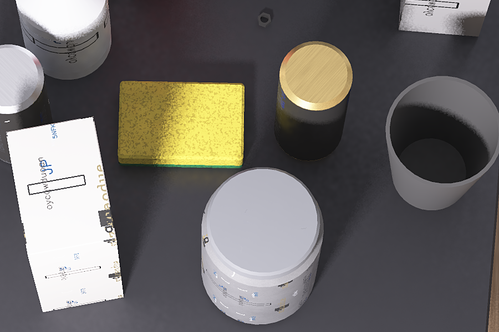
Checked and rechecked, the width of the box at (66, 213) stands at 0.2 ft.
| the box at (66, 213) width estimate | 0.2 ft |
